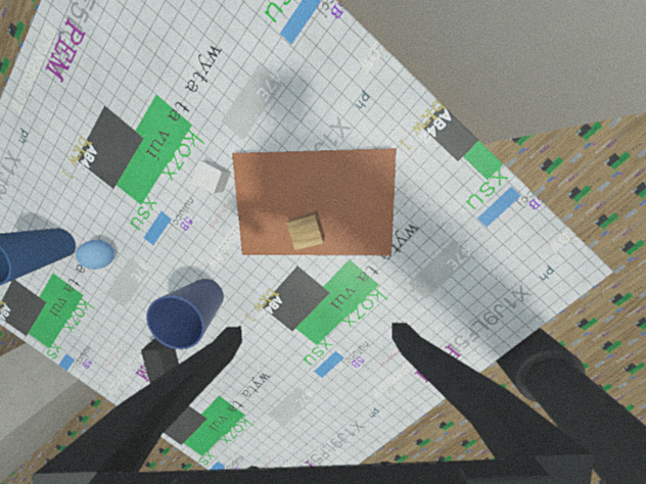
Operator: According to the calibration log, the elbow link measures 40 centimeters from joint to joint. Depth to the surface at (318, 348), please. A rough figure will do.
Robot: approx. 42 centimeters
